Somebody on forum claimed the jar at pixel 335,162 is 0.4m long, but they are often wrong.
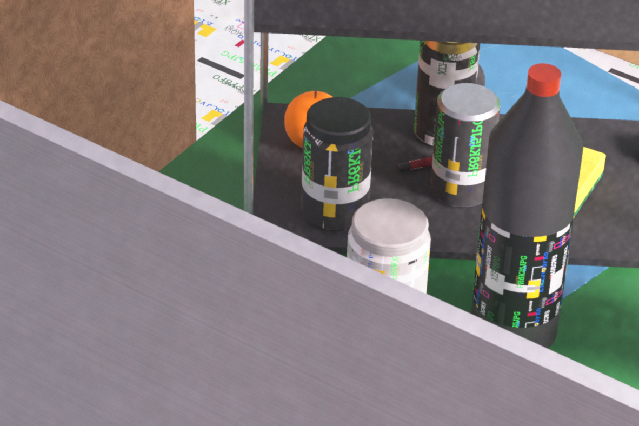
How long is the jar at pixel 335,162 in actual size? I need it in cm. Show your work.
Distance ≈ 197.8 cm
Endpoints: (333, 230), (339, 97)
Apparent size = sqrt((339 - 333)^2 + (230 - 97)^2) = 133 px
Focal length ≈ 1910 px
Physical size = distance * apparent size / focal length = 197.8 * 133 / 1910 = 13.8 cm
